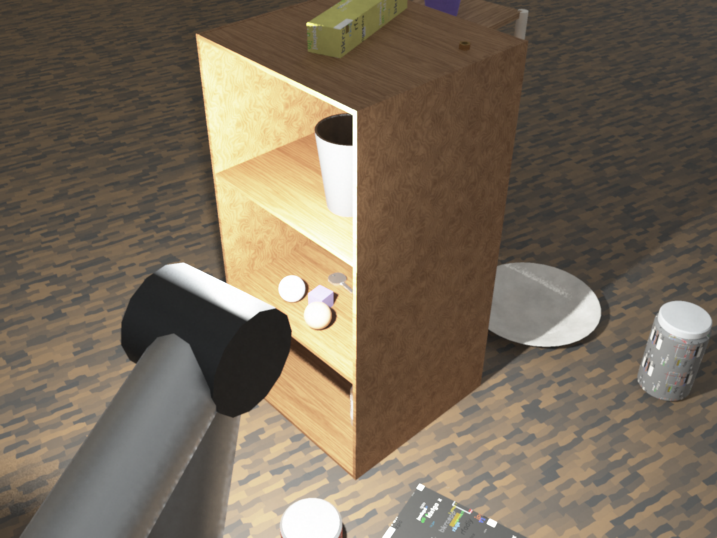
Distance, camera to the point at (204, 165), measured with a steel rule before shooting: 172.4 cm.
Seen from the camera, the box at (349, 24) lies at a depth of 82.6 cm.
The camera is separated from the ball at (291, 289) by 104.2 cm.
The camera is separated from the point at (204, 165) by 172.4 cm.
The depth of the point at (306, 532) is 95.5 cm.
